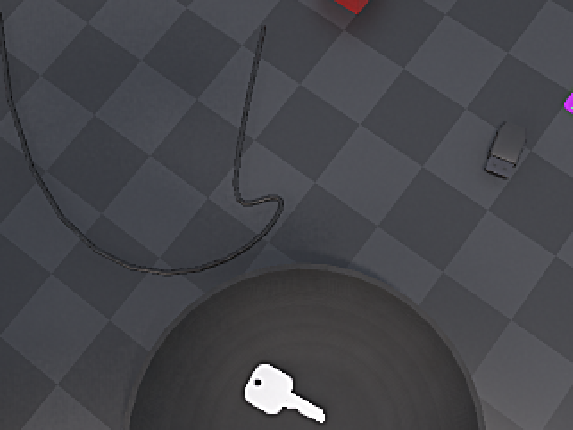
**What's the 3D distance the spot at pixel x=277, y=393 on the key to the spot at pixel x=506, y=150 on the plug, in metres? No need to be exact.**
0.19

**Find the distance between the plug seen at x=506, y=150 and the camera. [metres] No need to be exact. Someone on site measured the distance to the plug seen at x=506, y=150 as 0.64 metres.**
0.64

